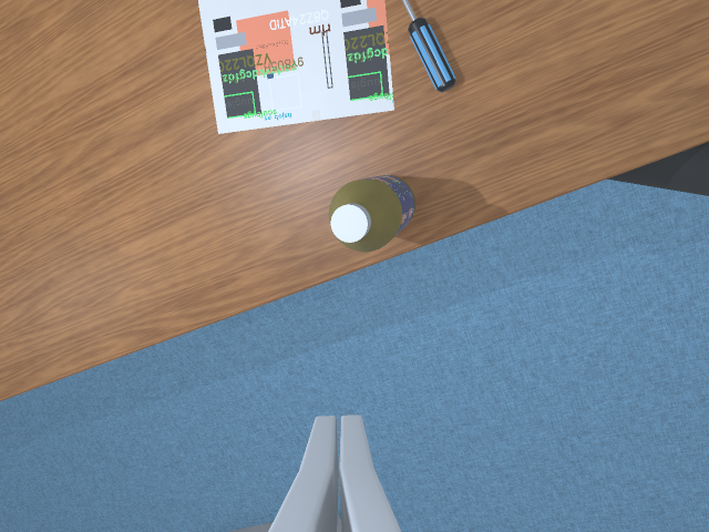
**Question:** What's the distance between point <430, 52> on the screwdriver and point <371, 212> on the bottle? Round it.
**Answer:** approximately 20 centimeters

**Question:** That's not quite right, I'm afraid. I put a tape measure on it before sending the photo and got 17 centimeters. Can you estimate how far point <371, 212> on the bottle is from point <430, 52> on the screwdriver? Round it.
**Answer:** 17 centimeters

